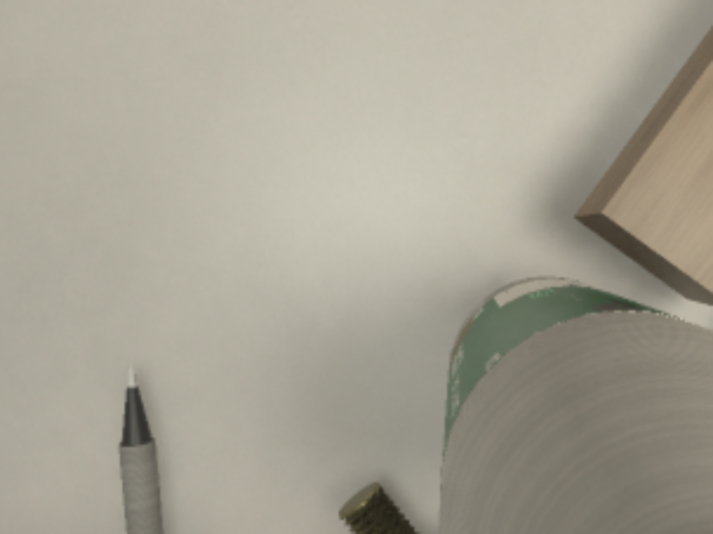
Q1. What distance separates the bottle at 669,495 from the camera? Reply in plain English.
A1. It's about 6.5 centimetres away.

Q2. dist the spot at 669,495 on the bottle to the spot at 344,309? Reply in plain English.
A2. Straight line: 15.4 centimetres.

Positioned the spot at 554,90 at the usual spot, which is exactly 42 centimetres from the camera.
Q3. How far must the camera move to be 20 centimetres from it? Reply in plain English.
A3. That comes to 22 centimetres.

